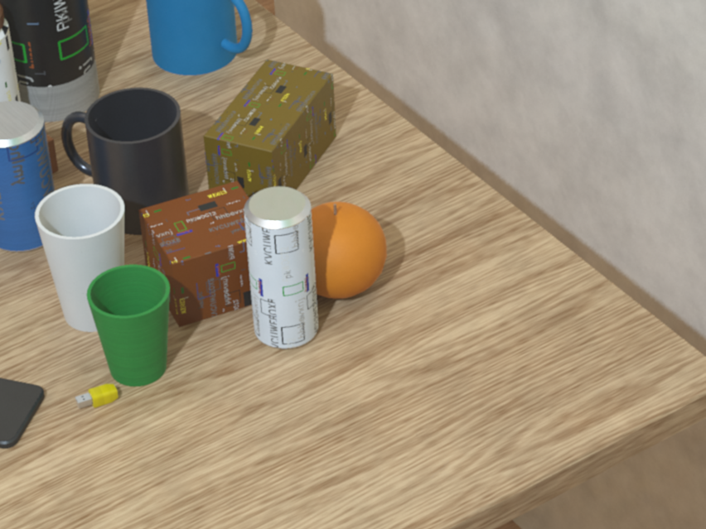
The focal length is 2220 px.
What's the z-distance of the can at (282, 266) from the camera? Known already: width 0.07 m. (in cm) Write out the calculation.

Physical size = 7.0 cm (your figure)
Edges: (249, 269), (314, 265)
Size in the image = √((314 − 249)² + (269 − 265)²) = 65 px
Depth = focal length × physical size ÷ size in the image = 2220 × 7.0 ÷ 65 = 239.1 cm
